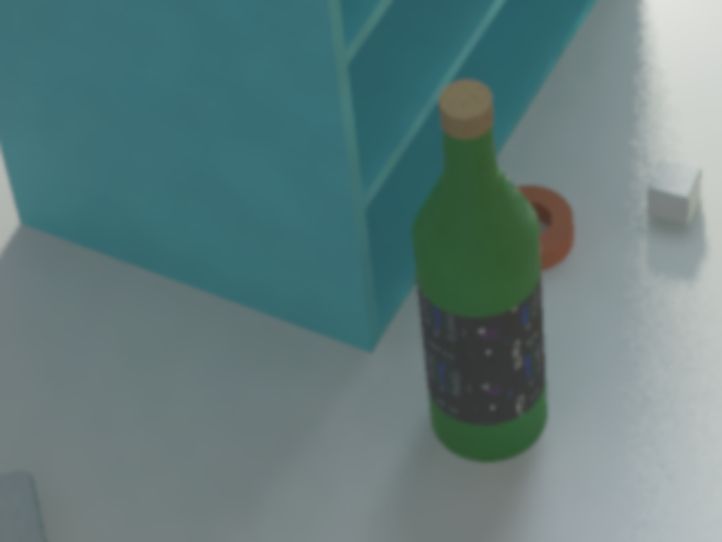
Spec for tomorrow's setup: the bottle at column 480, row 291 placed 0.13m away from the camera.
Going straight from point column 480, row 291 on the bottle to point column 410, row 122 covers 0.17m.
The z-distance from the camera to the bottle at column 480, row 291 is 1.69m.
